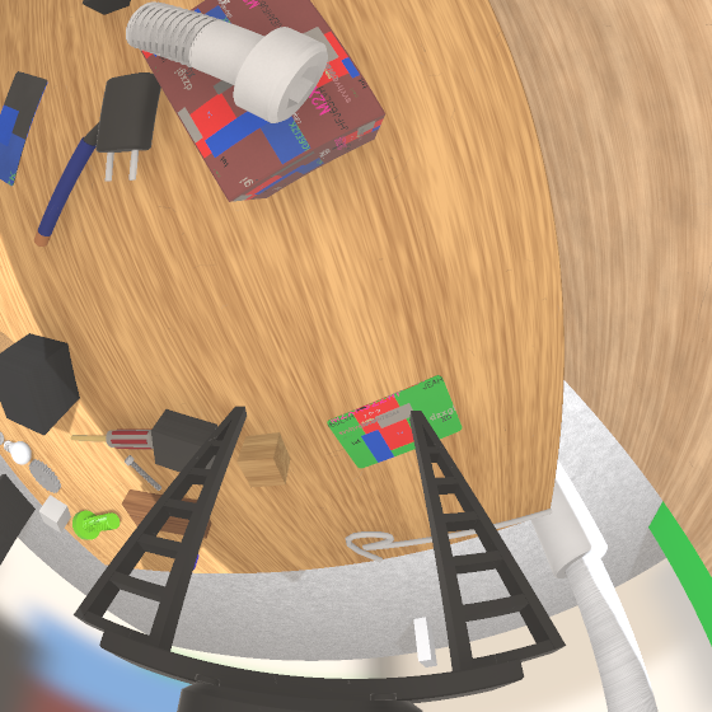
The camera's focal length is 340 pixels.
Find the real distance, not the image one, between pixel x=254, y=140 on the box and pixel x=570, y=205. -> 0.385 meters
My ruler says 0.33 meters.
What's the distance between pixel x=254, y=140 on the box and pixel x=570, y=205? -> 0.33 meters
